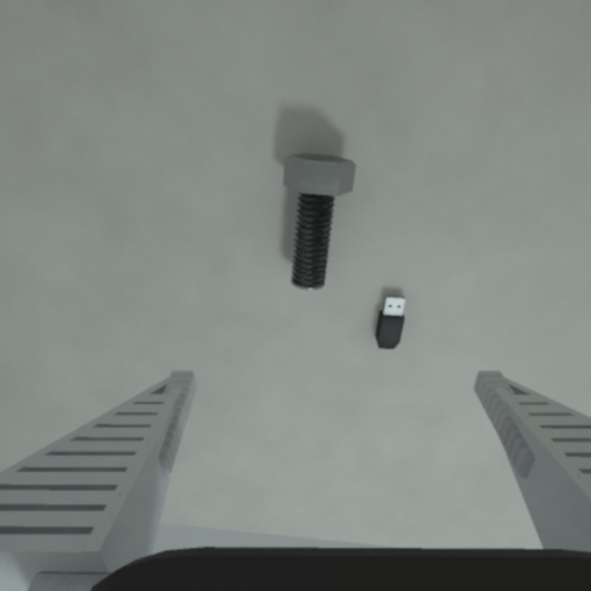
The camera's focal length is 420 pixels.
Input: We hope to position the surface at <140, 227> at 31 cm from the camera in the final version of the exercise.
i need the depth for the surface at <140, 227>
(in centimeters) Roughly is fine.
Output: 24 cm
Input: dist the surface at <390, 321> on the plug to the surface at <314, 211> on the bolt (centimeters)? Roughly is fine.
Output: 9 cm
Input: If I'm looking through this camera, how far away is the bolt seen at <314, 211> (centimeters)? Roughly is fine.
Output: 21 cm
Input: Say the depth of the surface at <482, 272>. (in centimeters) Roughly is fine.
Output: 25 cm
